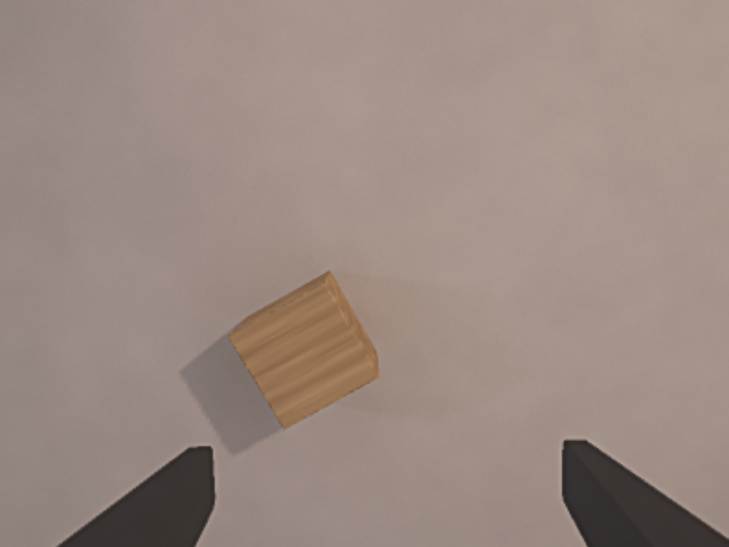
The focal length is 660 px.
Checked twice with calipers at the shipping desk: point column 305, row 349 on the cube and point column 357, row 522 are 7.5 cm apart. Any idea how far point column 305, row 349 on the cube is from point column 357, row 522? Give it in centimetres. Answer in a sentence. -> The answer is 7.5 cm.
